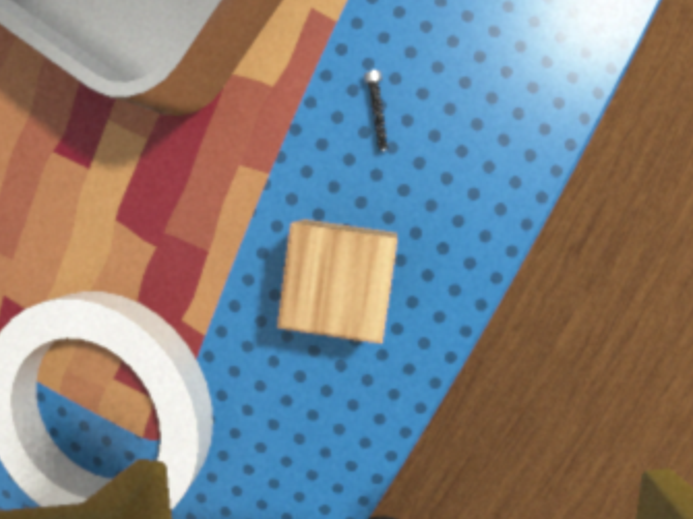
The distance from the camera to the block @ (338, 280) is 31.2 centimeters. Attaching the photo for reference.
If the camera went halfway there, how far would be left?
15.6 centimeters
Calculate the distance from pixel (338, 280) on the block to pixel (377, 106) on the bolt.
10.1 centimeters
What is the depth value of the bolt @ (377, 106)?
34.6 centimeters
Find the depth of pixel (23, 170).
37.2 centimeters
